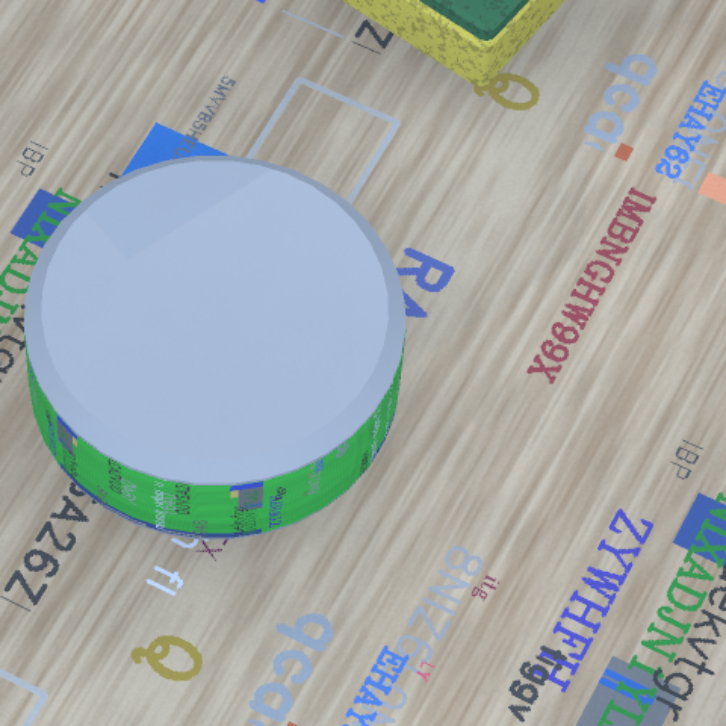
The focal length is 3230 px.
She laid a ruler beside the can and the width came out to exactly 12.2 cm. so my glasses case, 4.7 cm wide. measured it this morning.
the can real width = 12.2 cm
